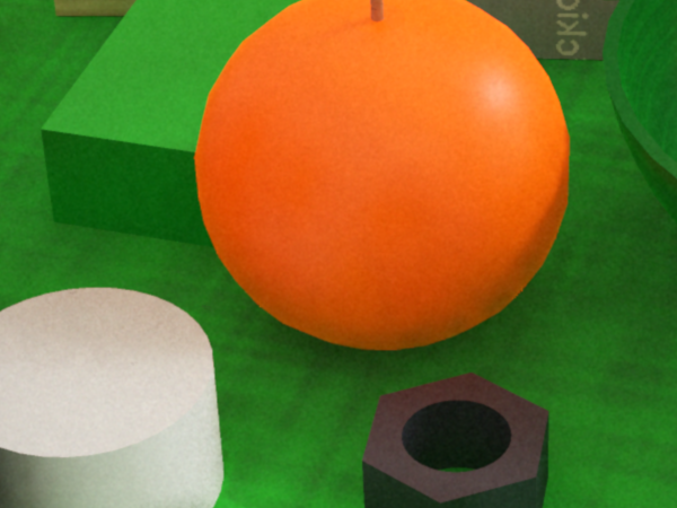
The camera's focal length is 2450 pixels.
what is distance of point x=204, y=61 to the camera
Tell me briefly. Measured from the camera, point x=204, y=61 is 544 millimeters away.
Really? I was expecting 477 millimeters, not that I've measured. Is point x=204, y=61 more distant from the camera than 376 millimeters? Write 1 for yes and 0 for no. 1
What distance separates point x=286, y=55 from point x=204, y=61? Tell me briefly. A straight line from point x=286, y=55 to point x=204, y=61 would be 79 millimeters long.
